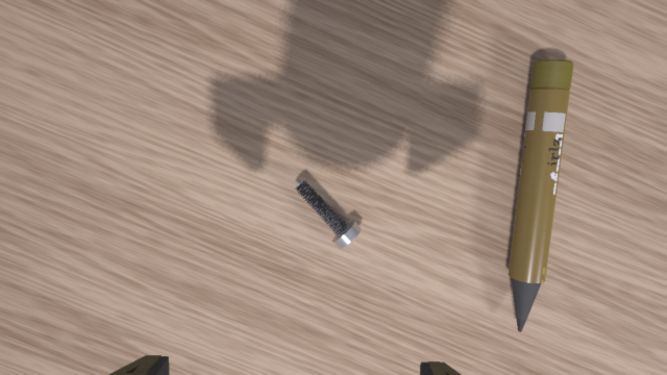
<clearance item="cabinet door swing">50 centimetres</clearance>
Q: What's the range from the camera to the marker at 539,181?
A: approximately 21.5 centimetres
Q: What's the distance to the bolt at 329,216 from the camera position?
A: approximately 22.4 centimetres
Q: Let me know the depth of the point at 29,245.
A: approximately 23.8 centimetres
